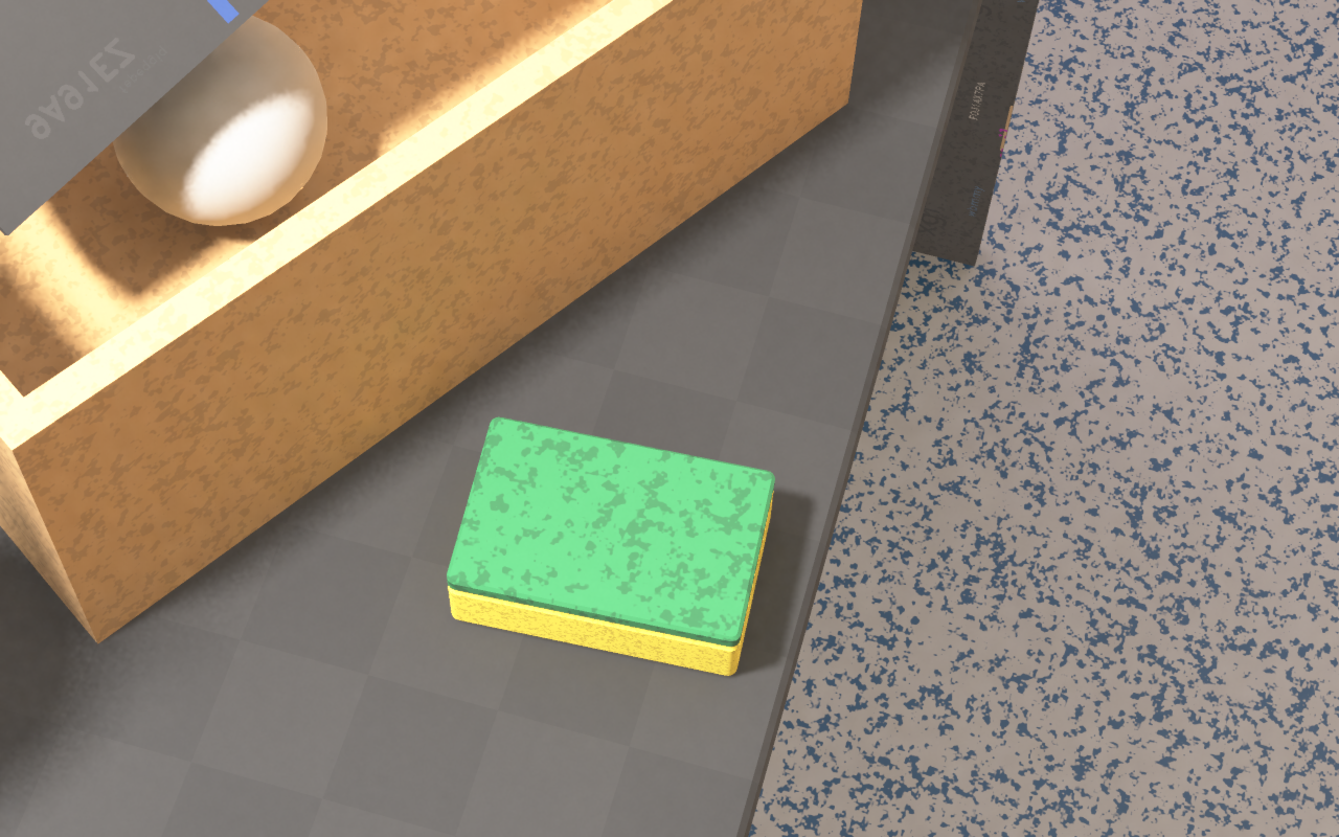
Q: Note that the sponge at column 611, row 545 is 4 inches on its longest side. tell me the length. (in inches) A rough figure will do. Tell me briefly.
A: The span of the sponge at column 611, row 545 along its longest direction is 4 inches.
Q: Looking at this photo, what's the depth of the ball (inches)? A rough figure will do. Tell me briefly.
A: The range from the camera to the ball is 35 inches.
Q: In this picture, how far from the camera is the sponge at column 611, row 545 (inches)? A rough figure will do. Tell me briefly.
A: The sponge at column 611, row 545 is at a depth of 33 inches.
